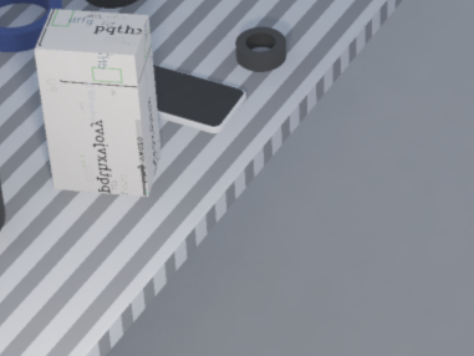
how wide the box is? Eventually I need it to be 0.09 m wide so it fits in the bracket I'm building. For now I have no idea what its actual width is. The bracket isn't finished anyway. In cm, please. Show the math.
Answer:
Depth ≈ 167.8 cm
Endpoints: (42, 107), (155, 97)
Apparent size = √((155 − 42)² + (107 − 97)²) = 113 px
Focal length ≈ 1790 px
Real size = depth × apparent size ÷ focal length = 167.8 × 113 ÷ 1790 = 10.6 cm
